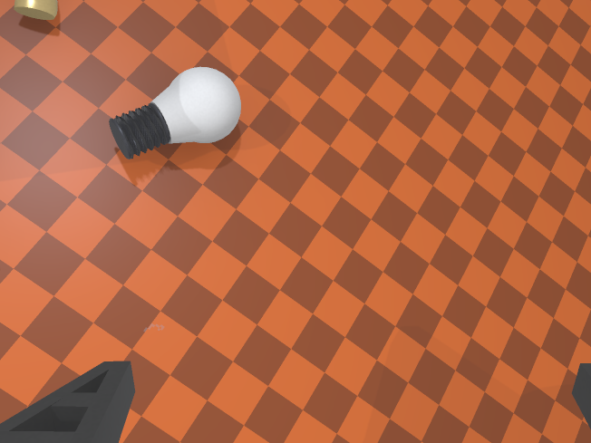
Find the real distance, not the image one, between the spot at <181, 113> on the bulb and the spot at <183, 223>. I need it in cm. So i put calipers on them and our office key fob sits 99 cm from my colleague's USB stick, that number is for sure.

roughly 3.6 cm

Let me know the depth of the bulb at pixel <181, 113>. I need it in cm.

roughly 17.2 cm

